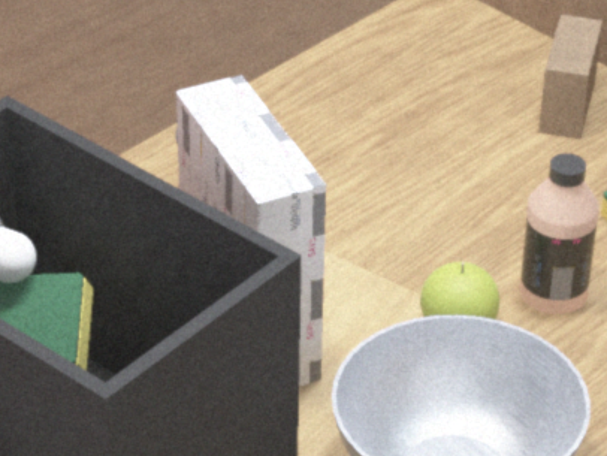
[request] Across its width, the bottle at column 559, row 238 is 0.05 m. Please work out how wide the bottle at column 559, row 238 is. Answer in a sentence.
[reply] Width-wise, the bottle at column 559, row 238 comes in at 0.05 m.
